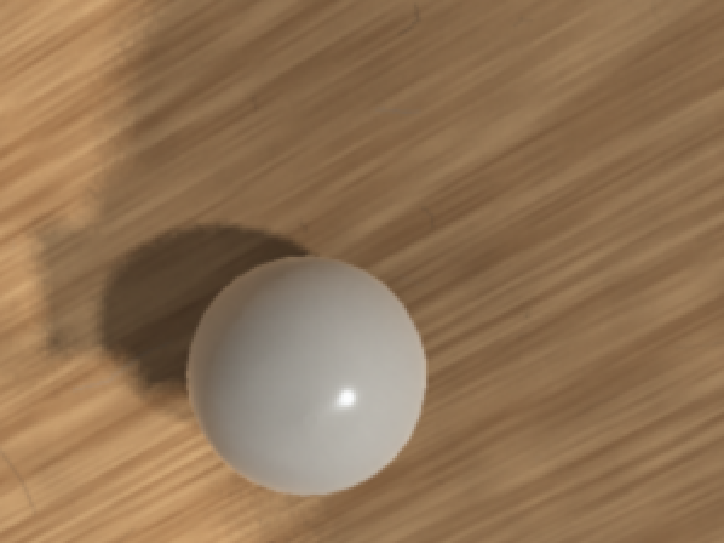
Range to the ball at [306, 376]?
Measured from the camera, the ball at [306, 376] is 17.4 cm away.
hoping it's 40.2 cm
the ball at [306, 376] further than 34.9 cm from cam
no
